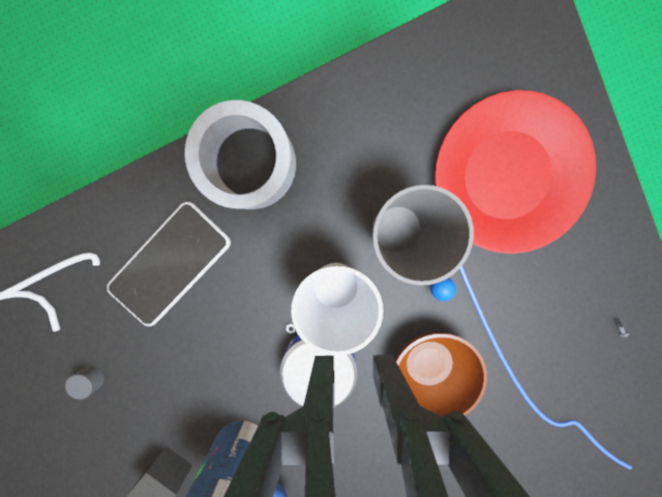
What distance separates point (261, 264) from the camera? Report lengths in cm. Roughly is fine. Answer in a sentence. I'd estimate 37 cm.
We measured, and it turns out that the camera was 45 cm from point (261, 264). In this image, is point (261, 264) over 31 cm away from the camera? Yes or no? Yes.
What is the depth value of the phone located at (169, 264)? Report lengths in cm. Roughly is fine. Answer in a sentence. The camera is 44 cm from the phone located at (169, 264).
